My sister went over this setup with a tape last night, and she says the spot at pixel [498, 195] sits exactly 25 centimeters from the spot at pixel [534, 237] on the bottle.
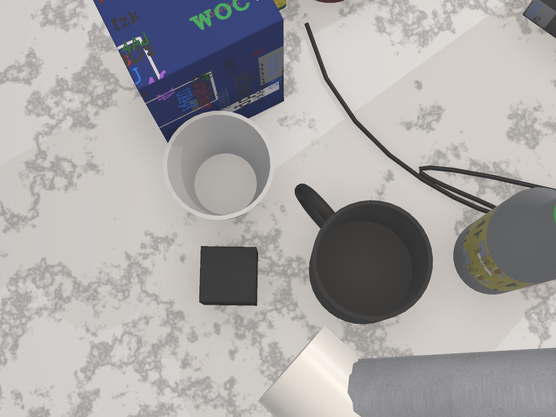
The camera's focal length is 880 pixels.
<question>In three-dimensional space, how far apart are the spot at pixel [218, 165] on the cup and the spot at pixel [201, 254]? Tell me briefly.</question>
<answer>11.5 centimeters</answer>
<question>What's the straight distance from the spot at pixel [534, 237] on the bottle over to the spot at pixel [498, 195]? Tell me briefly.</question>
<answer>25 centimeters</answer>
